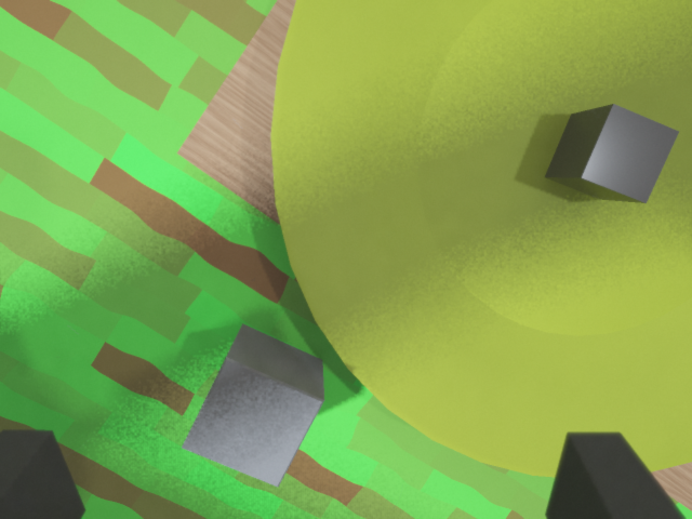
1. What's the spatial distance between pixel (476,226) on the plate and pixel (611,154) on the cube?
Around 5.4 centimeters.
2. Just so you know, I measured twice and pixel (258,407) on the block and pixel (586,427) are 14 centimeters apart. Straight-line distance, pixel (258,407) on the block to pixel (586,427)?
You said it's 14 centimeters.
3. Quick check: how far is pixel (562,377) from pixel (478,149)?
It comes to 10.6 centimeters.
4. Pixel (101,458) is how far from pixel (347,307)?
It comes to 13.2 centimeters.
